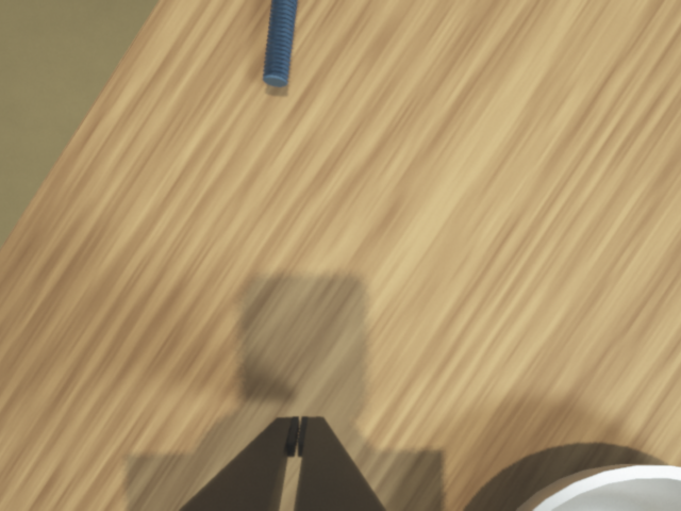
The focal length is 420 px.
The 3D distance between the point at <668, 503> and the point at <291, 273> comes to 5.3 in.
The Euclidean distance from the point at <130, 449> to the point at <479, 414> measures 4.5 in.
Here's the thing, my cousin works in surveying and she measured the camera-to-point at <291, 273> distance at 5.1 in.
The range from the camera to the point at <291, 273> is 5.1 in.
